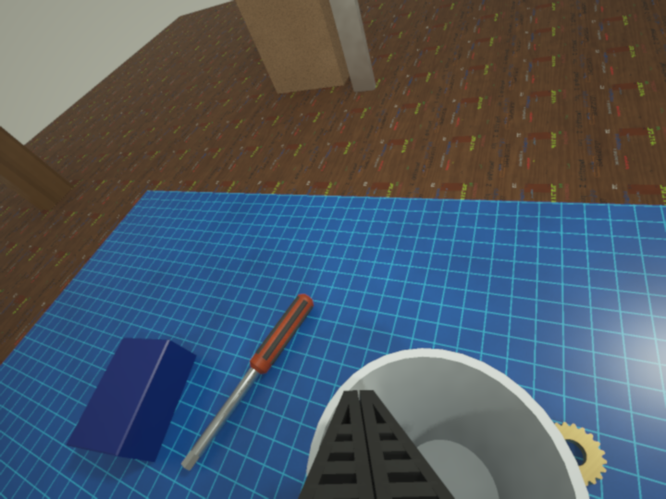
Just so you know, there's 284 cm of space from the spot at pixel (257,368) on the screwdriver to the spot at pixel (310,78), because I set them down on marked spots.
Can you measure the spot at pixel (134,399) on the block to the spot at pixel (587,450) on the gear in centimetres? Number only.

34.5

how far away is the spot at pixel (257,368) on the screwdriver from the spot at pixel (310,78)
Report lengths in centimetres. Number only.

284

